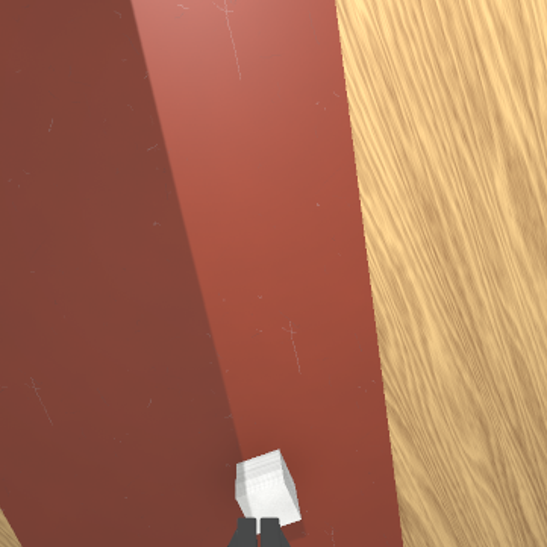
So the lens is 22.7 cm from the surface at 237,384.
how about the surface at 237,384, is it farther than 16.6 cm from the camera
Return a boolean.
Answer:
true
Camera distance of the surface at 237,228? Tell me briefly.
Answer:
The camera is 21 cm from the surface at 237,228.
